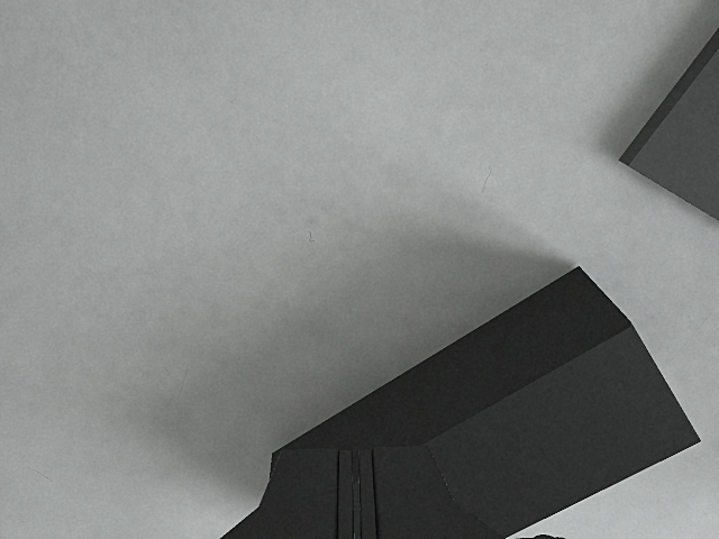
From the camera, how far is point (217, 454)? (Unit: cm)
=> 19.7cm
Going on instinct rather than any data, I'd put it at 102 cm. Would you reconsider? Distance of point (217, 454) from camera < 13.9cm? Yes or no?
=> no
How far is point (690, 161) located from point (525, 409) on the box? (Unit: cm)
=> 8.3cm
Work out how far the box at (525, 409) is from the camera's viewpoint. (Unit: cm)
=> 15cm
